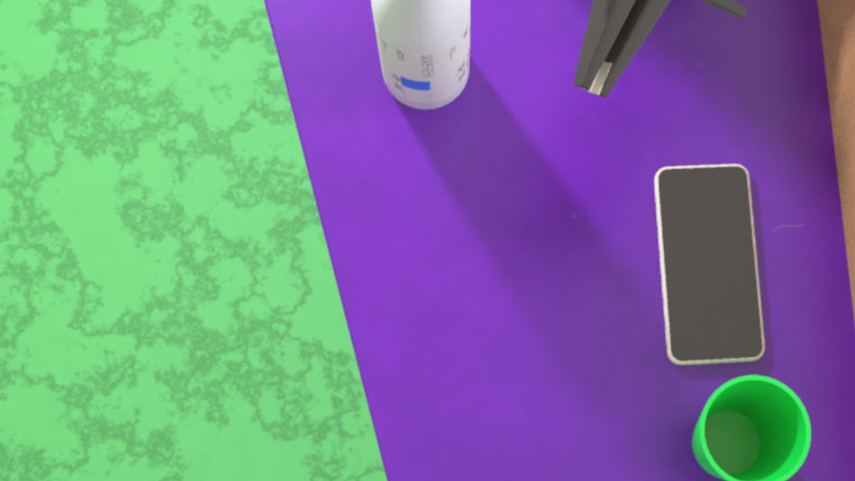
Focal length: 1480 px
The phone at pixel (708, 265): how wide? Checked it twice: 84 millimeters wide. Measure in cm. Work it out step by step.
Actual span = 8.4 cm (from the question)
No estimate is needed, so the answer is 8.4 cm.
